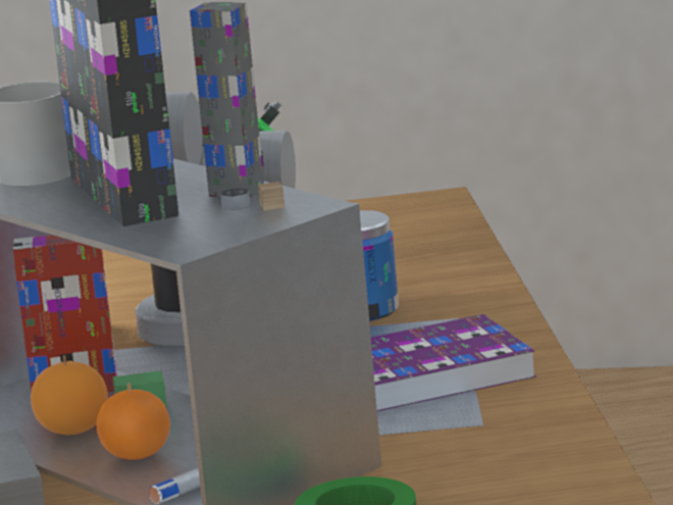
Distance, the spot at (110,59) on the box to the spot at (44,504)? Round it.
44 cm.
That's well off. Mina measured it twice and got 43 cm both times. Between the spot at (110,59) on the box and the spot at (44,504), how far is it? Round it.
43 cm.
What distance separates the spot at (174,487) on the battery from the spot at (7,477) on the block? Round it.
16 cm.
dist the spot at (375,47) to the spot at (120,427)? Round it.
272 cm.
